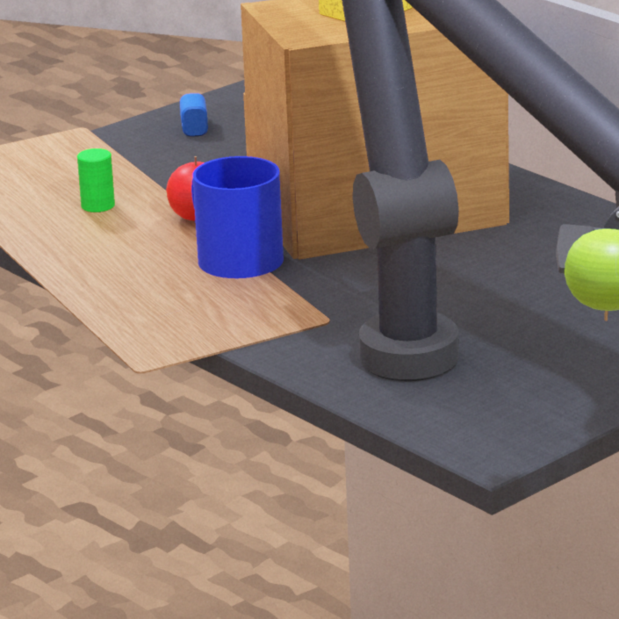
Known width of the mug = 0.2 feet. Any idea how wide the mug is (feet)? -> 0.2 feet
